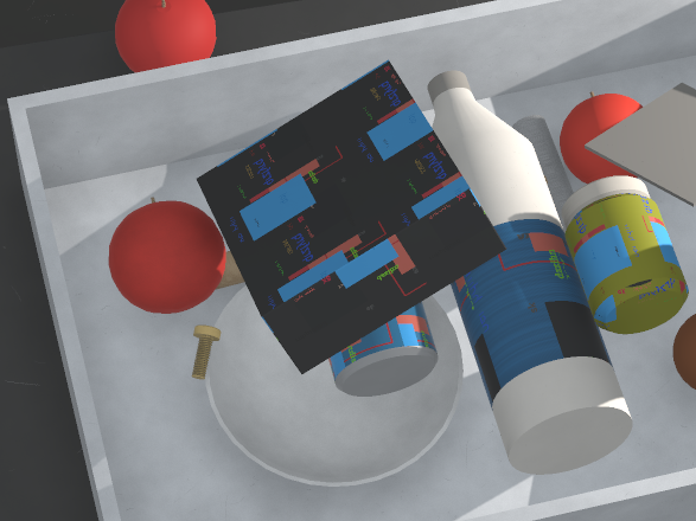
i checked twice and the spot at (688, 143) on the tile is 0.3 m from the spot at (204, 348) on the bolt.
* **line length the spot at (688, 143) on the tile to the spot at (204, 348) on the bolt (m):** 0.3
